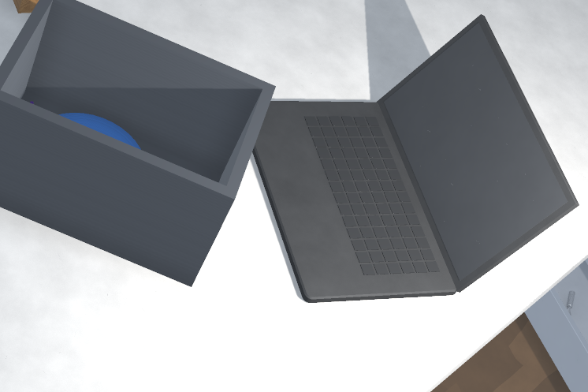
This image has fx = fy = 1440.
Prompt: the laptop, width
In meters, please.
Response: 0.36 metres

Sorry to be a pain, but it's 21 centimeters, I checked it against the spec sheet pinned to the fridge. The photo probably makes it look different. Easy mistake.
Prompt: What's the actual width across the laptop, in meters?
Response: 0.21 metres

